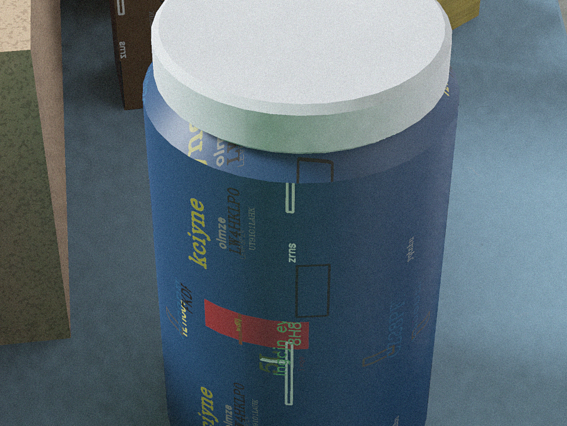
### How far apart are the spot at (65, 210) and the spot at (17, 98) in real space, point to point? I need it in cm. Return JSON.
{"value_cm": 11.8}

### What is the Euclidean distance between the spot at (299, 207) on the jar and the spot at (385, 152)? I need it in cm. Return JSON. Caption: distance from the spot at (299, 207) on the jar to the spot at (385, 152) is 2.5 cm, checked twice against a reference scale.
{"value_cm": 2.5}

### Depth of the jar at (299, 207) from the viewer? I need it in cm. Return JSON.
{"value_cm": 32.9}

